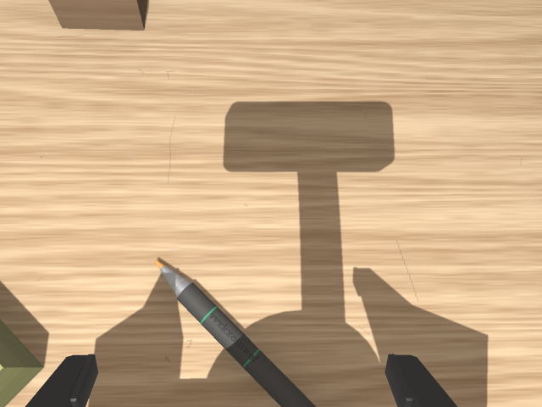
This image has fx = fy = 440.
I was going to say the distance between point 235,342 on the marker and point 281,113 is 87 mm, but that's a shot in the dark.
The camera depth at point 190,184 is 241 mm.
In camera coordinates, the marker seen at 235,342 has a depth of 204 mm.
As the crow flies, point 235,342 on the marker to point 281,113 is 133 mm.
